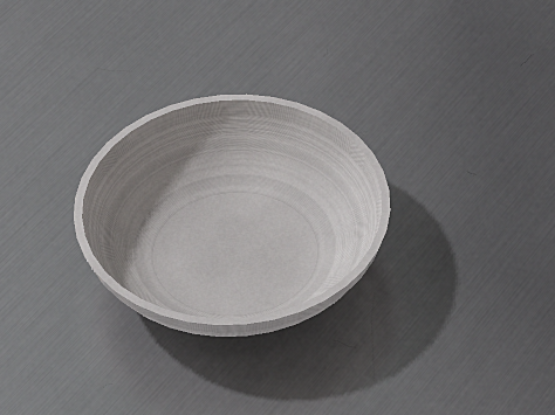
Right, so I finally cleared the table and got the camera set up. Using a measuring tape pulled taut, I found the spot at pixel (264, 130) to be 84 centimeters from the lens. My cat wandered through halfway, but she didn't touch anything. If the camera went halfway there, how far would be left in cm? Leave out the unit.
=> 42
